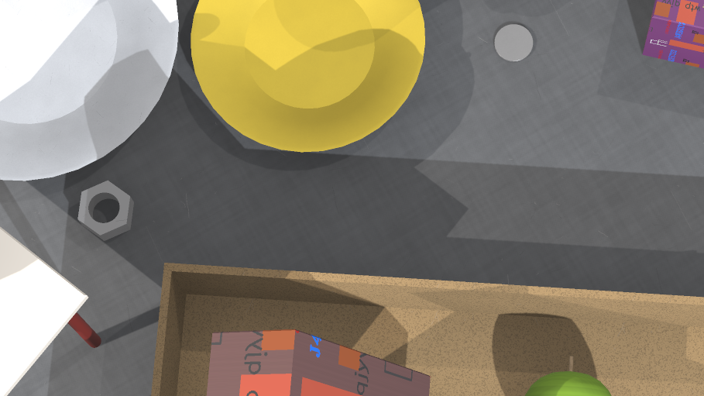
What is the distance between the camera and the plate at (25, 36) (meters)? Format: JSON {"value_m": 1.46}
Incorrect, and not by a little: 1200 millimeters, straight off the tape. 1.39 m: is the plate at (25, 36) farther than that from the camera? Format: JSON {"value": false}
